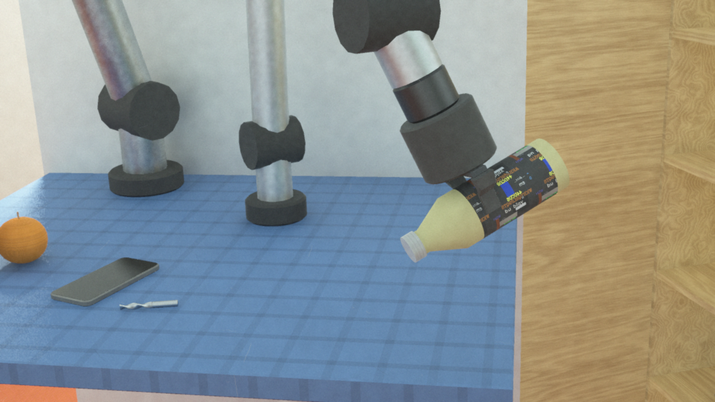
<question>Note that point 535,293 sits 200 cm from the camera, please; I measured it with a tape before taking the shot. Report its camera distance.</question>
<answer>The camera is 200 cm from point 535,293.</answer>
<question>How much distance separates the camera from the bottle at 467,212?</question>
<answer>103 cm.</answer>
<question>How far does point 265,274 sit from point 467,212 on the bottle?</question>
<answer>45 cm</answer>
